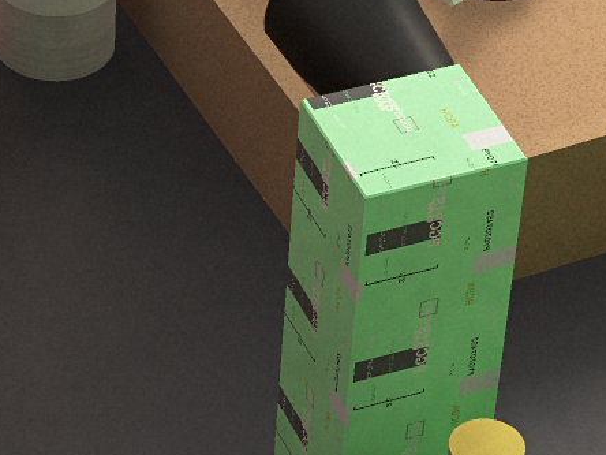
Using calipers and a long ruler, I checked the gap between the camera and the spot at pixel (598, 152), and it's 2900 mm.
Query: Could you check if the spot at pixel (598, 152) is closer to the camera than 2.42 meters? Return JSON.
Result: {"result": false}
